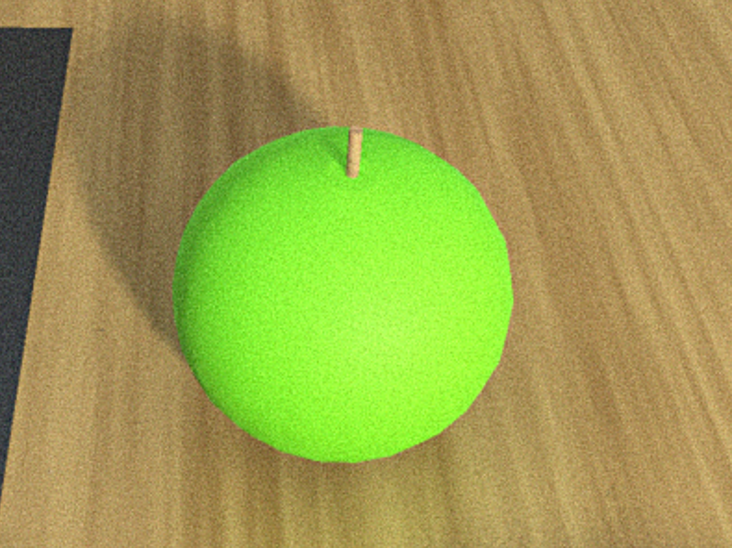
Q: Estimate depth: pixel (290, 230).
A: 8.1in
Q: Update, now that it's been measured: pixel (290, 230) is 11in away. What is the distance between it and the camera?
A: 11in
